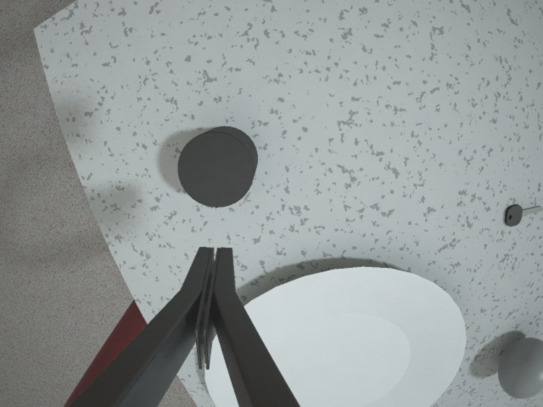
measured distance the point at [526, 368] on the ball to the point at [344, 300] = 21.3 cm
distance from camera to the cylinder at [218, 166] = 18.2 cm
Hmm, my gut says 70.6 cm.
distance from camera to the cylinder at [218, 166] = 18.2 cm
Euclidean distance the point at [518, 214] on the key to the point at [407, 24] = 17.8 cm
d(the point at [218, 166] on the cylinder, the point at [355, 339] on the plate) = 19 cm
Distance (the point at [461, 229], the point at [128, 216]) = 26.3 cm
